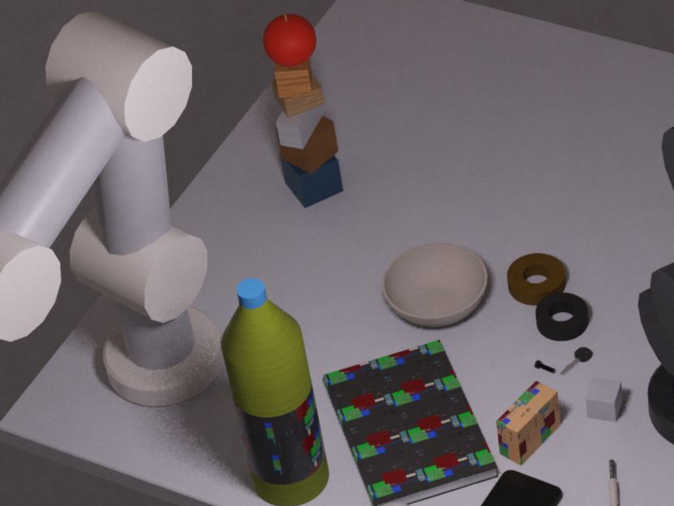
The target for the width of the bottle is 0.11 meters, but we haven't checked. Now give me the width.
Approximately 0.09 meters.
